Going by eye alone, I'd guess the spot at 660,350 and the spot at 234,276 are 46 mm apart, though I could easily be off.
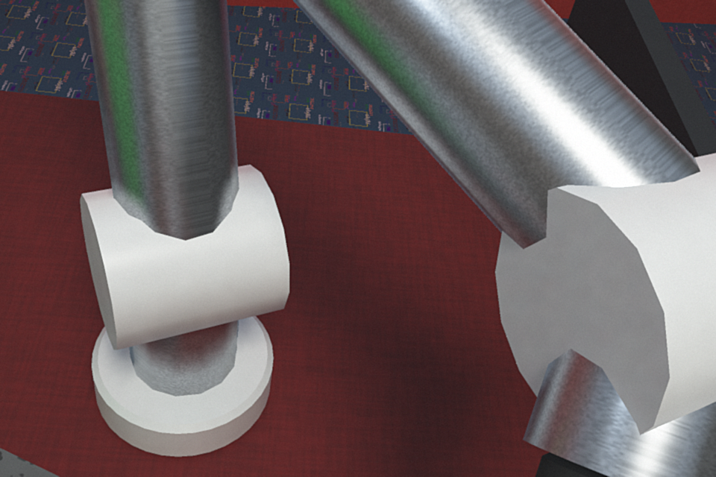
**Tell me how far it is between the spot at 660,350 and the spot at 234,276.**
251 mm

